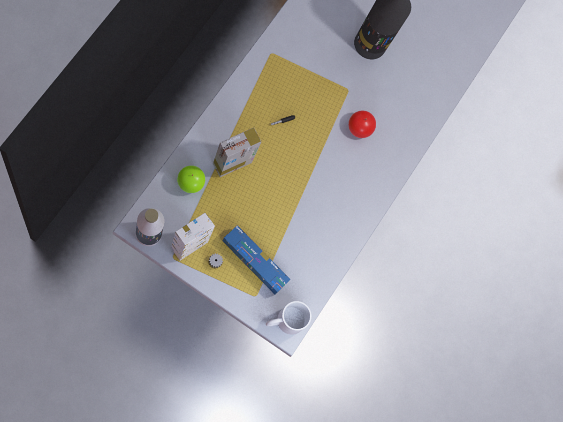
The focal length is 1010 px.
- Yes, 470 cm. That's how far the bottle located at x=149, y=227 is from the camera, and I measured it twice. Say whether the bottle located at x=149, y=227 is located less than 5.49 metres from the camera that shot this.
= Yes
